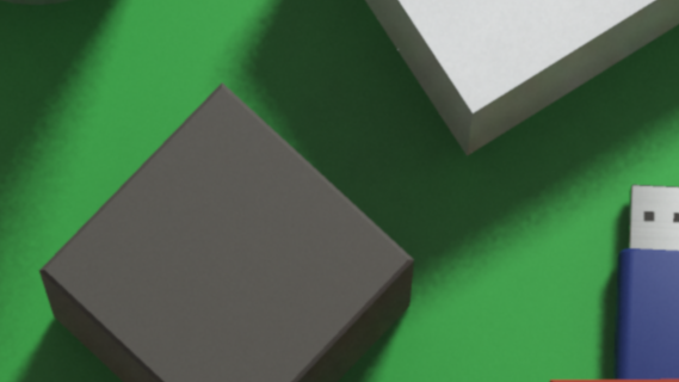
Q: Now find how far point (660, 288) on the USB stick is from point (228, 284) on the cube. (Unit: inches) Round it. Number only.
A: 3
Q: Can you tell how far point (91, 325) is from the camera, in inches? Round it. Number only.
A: 32
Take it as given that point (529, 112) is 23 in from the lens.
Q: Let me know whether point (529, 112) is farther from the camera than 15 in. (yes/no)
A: Yes
